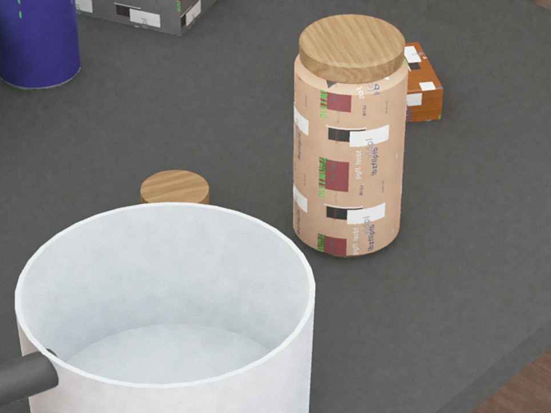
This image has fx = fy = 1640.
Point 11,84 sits 50.7 inches from the camera.
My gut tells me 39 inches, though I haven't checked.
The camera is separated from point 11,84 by 50.7 inches.
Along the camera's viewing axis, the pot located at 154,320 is 41.1 inches out.
